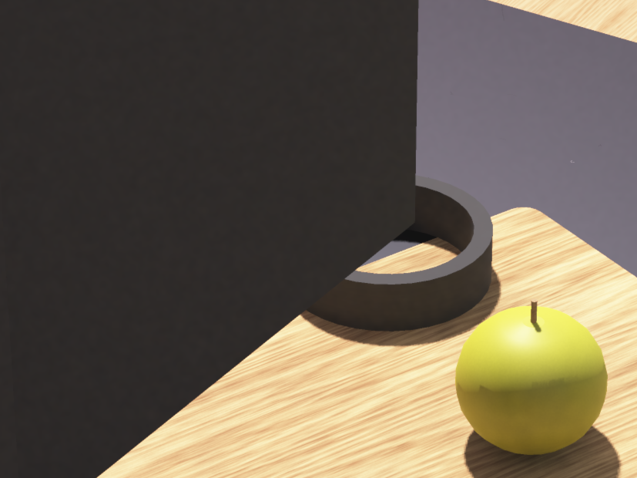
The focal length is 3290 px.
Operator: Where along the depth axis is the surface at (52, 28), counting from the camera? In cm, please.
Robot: About 105.6 cm
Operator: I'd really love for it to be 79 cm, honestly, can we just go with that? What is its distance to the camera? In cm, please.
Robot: About 105.6 cm
